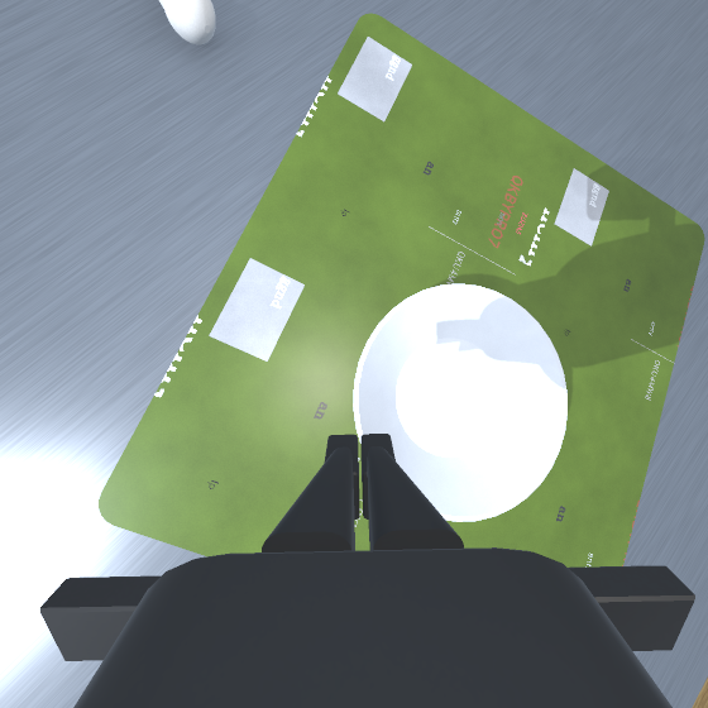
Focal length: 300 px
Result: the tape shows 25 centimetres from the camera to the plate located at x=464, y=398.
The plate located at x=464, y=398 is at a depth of 25 centimetres.
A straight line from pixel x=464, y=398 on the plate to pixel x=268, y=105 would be 29.4 centimetres long.
